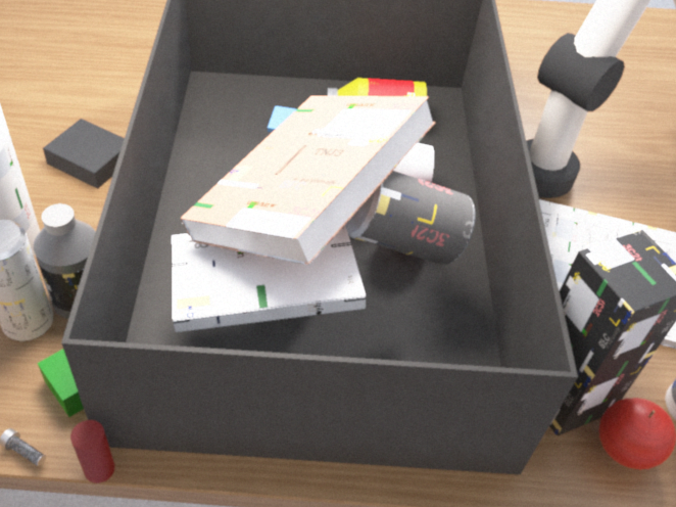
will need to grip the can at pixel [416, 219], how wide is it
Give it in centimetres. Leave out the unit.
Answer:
7.2
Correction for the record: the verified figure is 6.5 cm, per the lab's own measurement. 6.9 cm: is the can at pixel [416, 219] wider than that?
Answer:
No
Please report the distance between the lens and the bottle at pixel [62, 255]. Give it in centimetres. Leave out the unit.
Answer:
67.7
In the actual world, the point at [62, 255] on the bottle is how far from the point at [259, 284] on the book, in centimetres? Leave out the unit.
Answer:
18.3
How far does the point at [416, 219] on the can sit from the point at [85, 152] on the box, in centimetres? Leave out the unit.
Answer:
40.8
